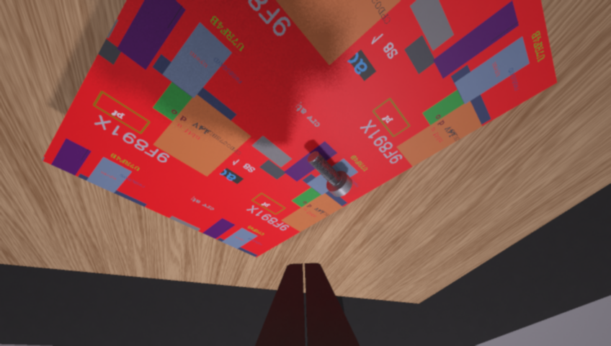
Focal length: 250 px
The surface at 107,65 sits 0.108m from the camera.
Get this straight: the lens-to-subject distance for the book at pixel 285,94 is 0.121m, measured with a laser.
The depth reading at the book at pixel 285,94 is 0.121m.
